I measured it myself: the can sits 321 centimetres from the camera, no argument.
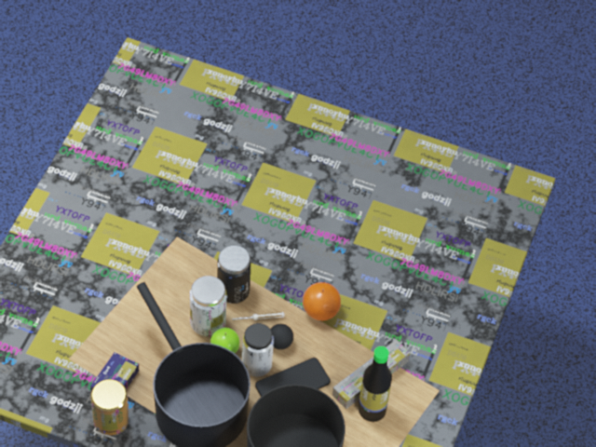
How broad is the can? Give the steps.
Distance ≈ 321.0 cm (your figure)
Endpoints: (92, 407), (128, 407)
Apparent span = 128 − 92 = 36 px
Focal length ≈ 1740 px
Real span = distance × apparent span ÷ focal length = 321.0 × 36 ÷ 1740 = 6.6 cm
